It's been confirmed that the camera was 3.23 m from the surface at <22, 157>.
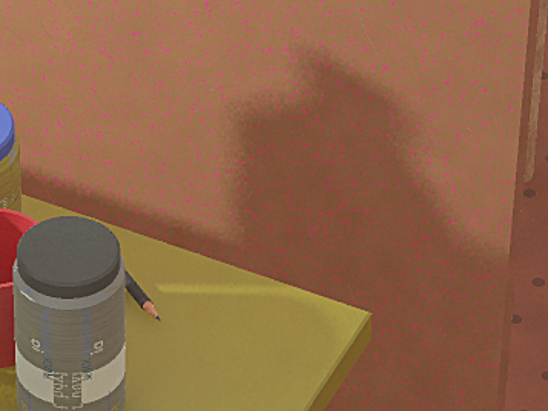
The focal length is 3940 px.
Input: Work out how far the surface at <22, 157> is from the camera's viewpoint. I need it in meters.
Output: 3.23 m
